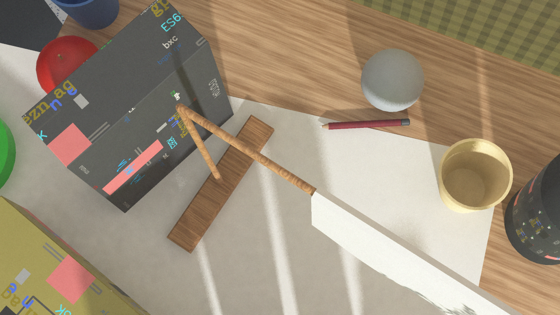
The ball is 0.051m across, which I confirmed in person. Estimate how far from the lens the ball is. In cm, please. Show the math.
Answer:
Real size ~ 5.1 cm (as stated)
Edge pixels: (361, 80), (424, 80)
Apparent size = 424 - 361 = 63 px
Focal length ~ 860 px
Depth = focal length * real size / apparent size = 860 * 5.1 / 63 = 69.6 cm
